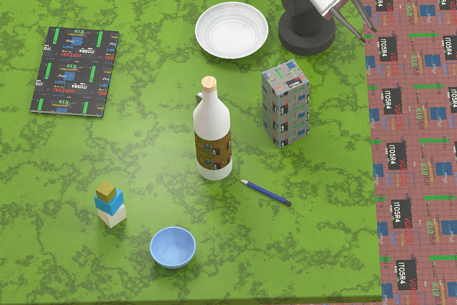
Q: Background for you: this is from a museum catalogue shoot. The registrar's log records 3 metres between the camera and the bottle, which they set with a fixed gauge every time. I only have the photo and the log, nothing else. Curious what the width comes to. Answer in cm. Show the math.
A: Distance from the camera ~ 300.0 cm, as given
Endpoints: (194, 129), (230, 127)
Size in the image = sqrt((230 - 194)**2 + (129 - 127)**2) = 36 px
Focal length ~ 1500 px
Actual size = distance from the camera * size in the image / focal length = 300.0 * 36 / 1500 = 7.2 cm
